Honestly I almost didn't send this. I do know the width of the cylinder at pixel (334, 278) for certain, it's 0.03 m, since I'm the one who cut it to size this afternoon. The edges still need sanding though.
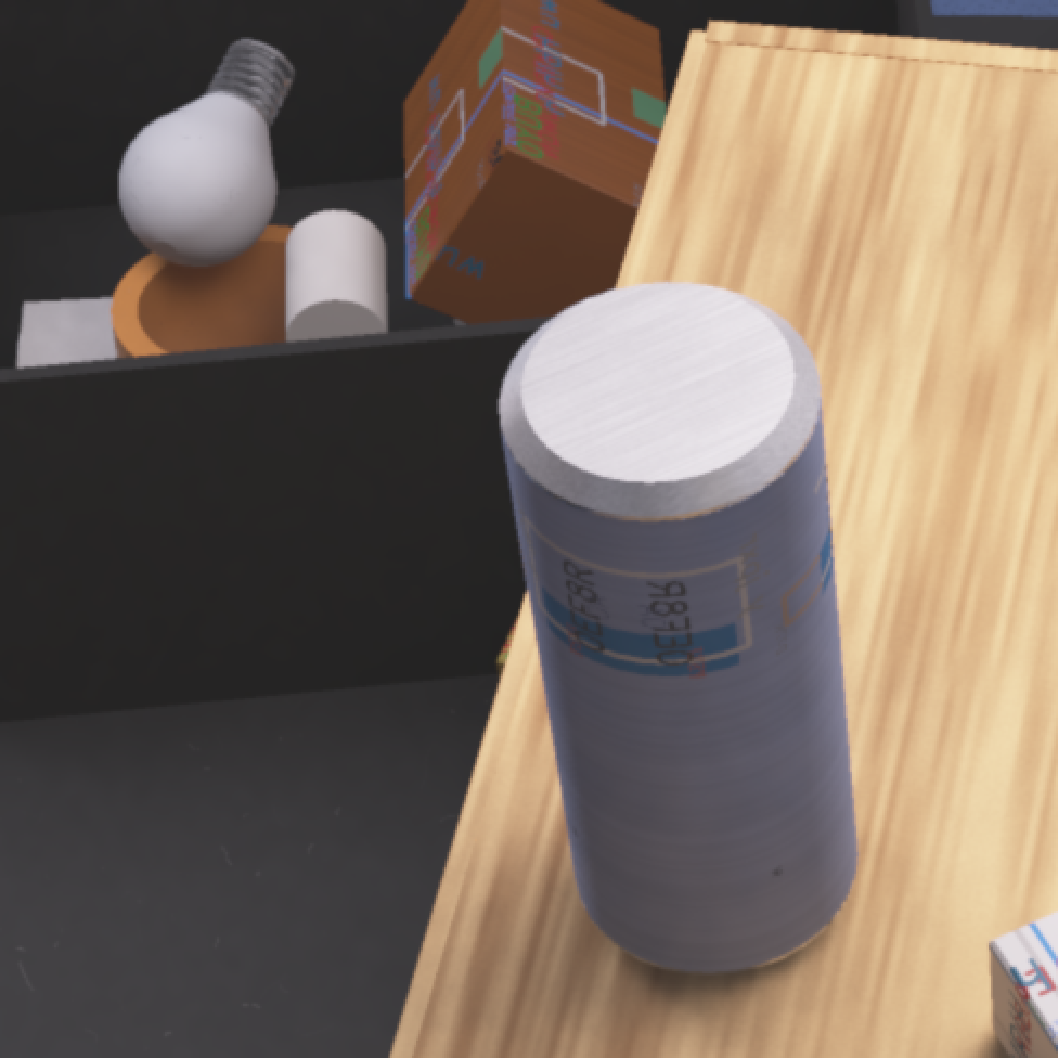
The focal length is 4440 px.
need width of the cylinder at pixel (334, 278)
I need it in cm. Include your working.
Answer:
True size = 3.0 cm (as stated)
Answer: 3.0 cm
